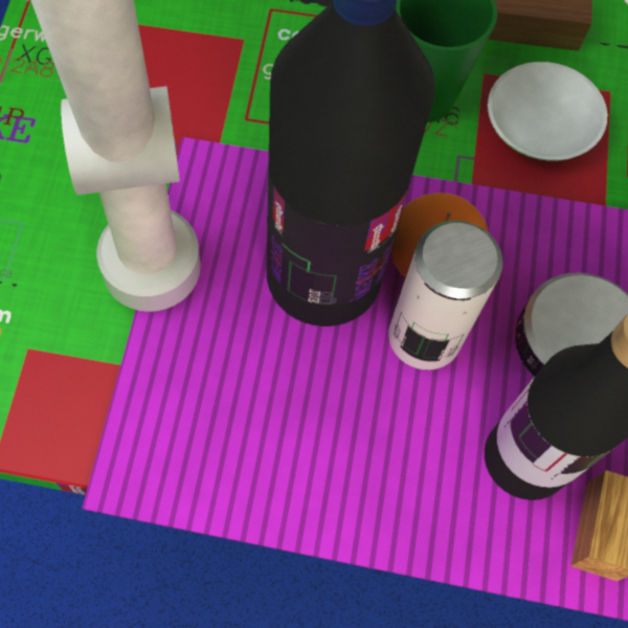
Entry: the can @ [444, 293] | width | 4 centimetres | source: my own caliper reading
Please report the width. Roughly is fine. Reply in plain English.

4 centimetres wide.

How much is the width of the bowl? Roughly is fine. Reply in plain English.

7 centimetres wide.

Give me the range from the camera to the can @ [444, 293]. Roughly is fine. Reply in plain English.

The depth is 45 centimetres.

